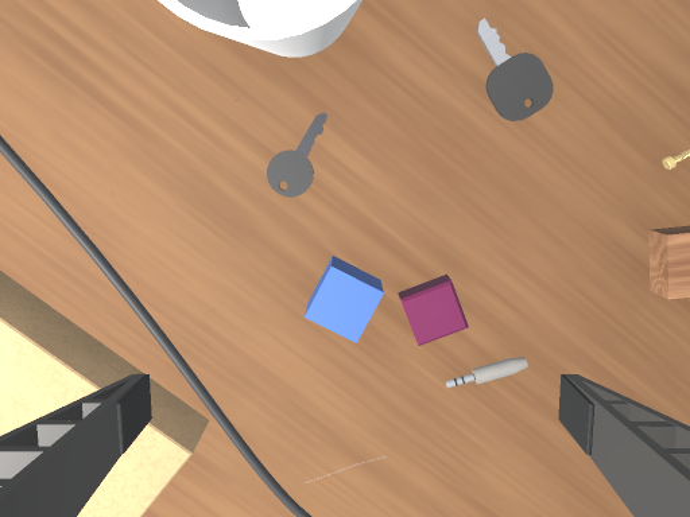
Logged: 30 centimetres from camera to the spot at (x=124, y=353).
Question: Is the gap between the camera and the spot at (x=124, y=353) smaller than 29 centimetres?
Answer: no

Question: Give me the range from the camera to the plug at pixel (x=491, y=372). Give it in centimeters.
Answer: ~29 centimetres

